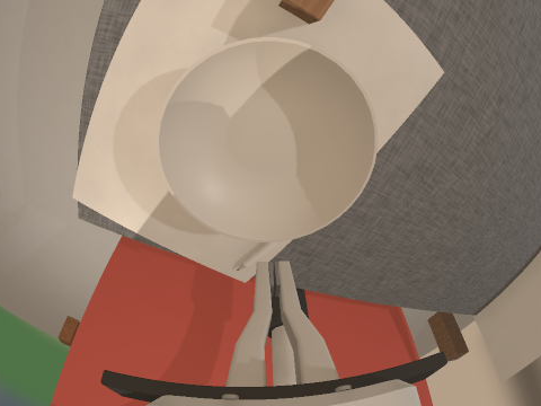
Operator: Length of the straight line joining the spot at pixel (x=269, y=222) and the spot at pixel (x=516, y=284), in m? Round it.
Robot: 0.88 metres
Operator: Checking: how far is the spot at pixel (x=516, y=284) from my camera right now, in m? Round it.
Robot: 0.52 metres
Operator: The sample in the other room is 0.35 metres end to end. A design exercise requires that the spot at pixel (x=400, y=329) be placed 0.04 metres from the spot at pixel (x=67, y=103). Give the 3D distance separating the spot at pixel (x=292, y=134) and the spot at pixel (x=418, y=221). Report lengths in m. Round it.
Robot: 0.24 metres
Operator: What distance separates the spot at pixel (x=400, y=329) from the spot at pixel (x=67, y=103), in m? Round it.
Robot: 1.87 metres
